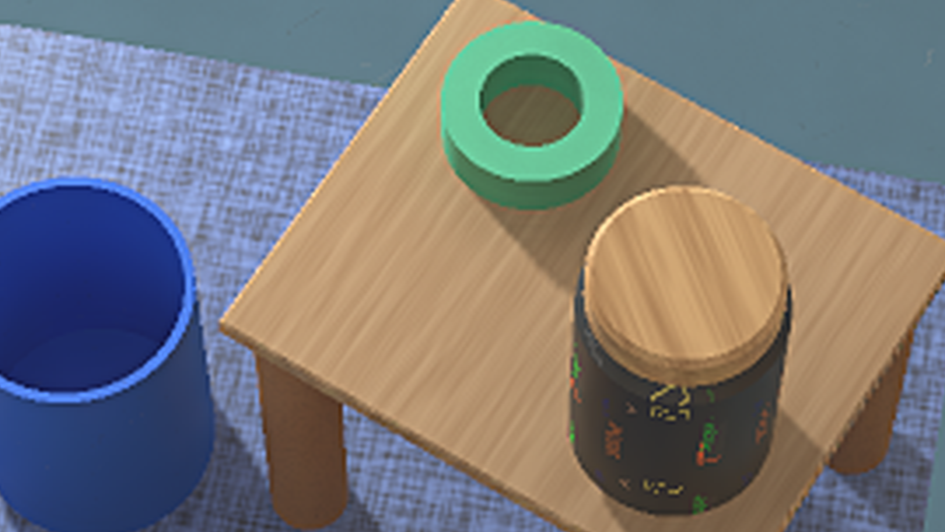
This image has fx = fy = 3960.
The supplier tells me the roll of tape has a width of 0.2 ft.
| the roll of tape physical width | 0.2 ft. |
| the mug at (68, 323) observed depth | 4.9 ft. |
